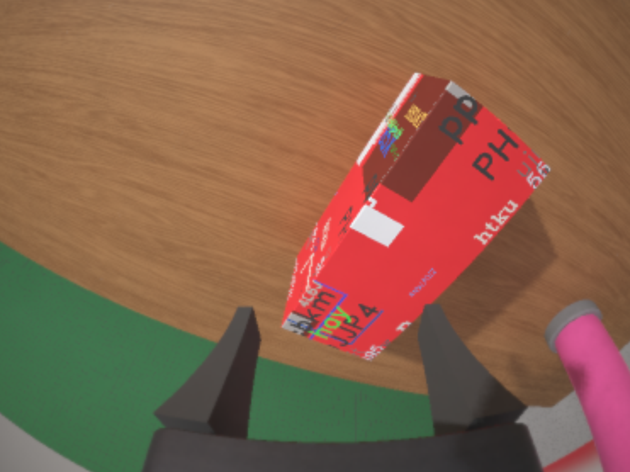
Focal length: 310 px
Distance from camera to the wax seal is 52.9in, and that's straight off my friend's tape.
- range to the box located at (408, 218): 6.4in
